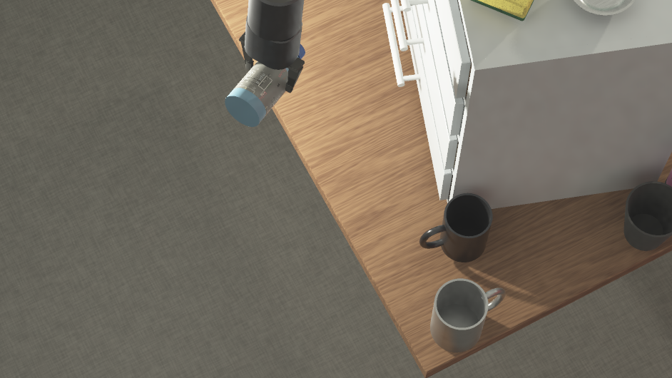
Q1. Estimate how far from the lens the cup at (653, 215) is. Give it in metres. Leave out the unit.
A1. 2.2

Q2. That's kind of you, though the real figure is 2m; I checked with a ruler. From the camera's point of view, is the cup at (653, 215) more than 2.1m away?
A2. no

